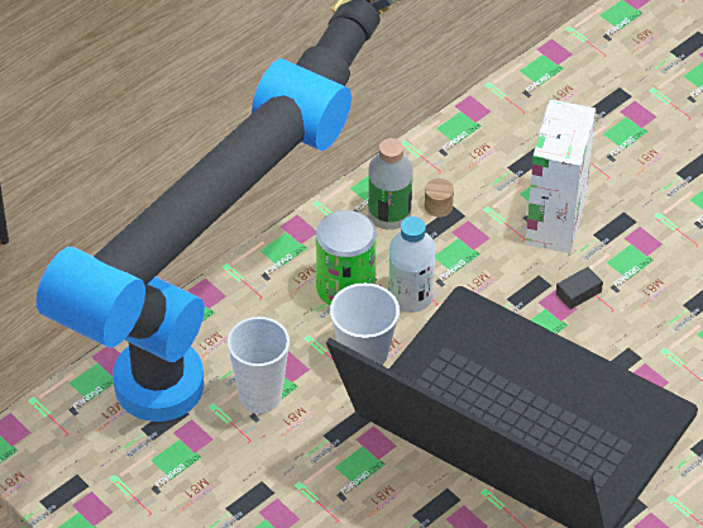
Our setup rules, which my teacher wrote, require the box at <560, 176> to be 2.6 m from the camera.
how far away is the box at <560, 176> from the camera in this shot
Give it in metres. 3.2 m
